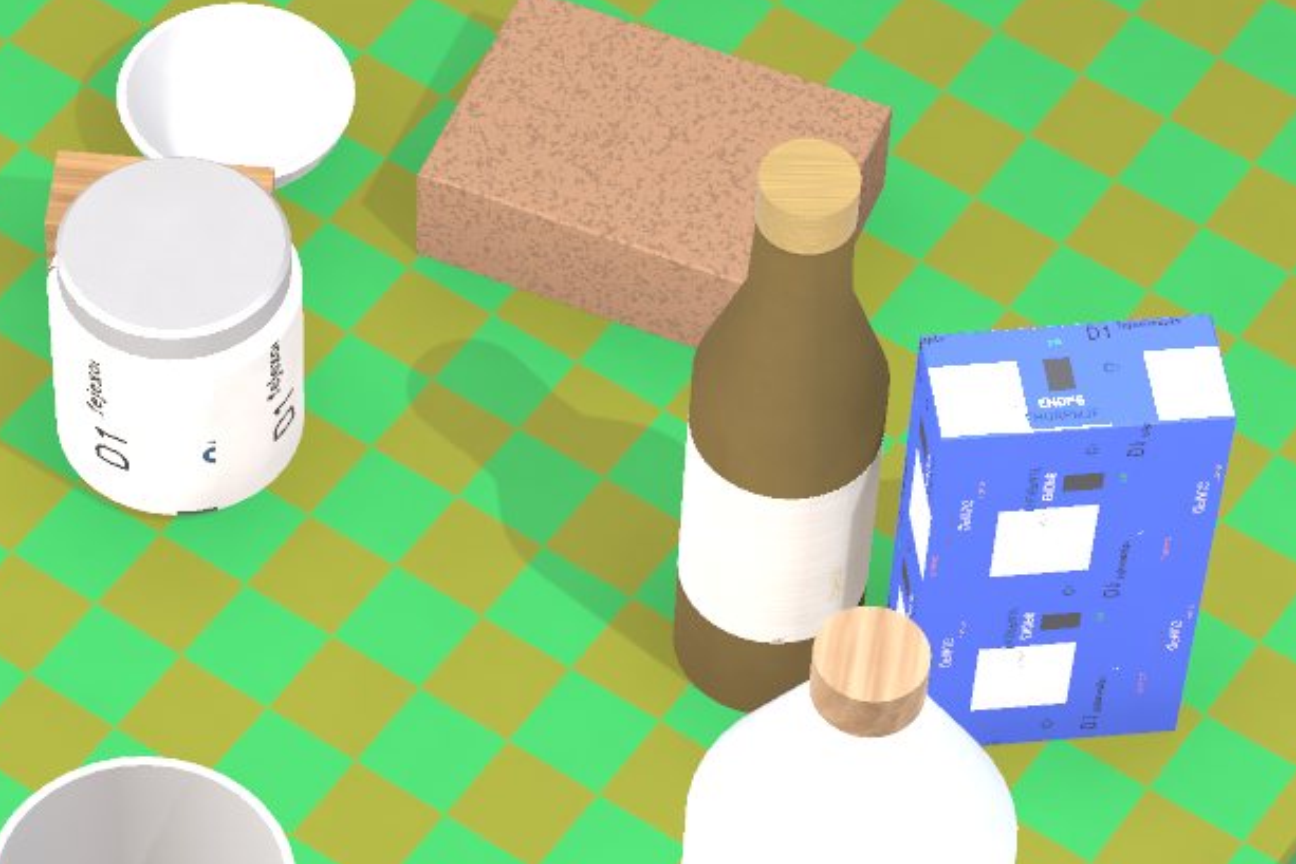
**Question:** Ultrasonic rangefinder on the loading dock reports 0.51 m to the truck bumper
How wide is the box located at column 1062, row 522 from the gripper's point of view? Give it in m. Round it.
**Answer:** 0.1 m

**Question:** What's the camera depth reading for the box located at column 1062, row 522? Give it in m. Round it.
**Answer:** 1.7 m

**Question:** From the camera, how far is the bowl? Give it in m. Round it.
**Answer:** 2 m

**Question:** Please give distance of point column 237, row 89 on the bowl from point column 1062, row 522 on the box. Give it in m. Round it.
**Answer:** 0.4 m

